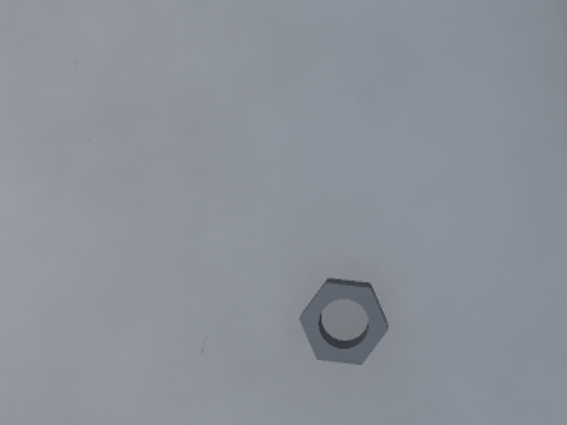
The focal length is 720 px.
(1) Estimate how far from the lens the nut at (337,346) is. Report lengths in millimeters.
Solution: About 297mm
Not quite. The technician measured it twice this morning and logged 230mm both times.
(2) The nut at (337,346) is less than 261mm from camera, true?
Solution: Yes
